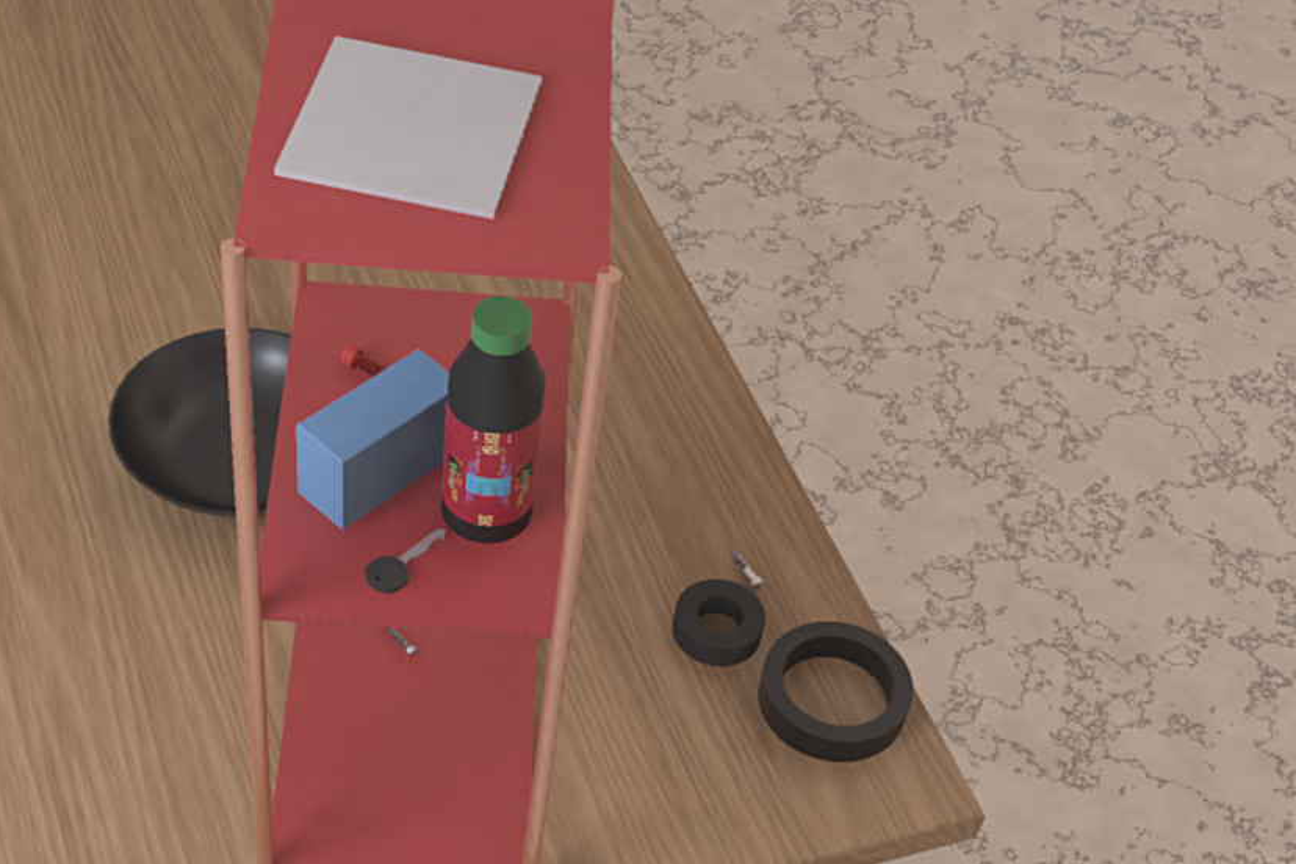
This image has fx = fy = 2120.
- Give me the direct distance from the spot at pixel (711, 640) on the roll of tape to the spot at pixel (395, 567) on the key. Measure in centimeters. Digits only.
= 36.1
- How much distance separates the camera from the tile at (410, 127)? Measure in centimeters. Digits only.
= 98.1
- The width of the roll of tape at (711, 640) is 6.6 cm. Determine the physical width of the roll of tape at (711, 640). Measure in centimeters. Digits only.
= 6.6
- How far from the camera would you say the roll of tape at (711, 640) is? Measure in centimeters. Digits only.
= 159.5
